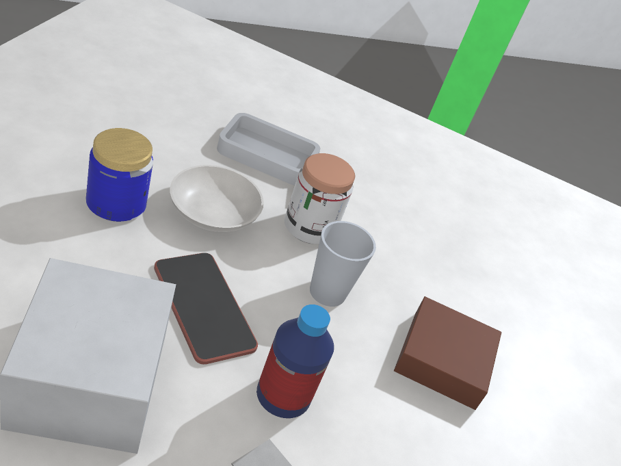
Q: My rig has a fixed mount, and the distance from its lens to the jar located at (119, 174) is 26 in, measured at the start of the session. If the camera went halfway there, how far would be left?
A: It works out to 13 in.
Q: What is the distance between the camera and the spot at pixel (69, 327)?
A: Measured from the camera, the spot at pixel (69, 327) is 20.6 in away.
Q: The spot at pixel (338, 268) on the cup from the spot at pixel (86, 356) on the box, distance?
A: A string stretched from the spot at pixel (338, 268) on the cup to the spot at pixel (86, 356) on the box would measure 9.2 in.
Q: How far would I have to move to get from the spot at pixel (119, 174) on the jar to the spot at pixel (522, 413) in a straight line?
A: Between the spot at pixel (119, 174) on the jar and the spot at pixel (522, 413), the distance is 16 in.
